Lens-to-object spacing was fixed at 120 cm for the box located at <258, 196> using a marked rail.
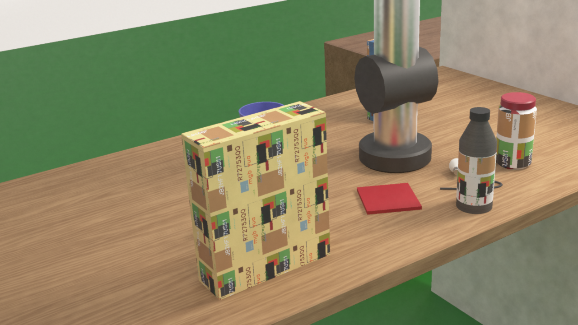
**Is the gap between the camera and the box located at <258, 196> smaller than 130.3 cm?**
Yes

